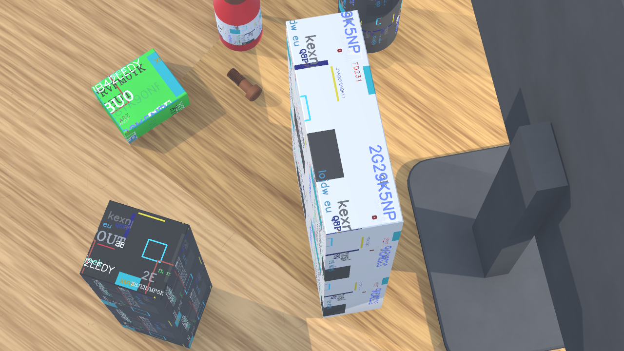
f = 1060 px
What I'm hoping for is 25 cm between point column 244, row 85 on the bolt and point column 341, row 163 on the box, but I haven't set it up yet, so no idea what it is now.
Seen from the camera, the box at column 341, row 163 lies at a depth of 82 cm.
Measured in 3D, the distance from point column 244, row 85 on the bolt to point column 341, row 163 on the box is 35 cm.
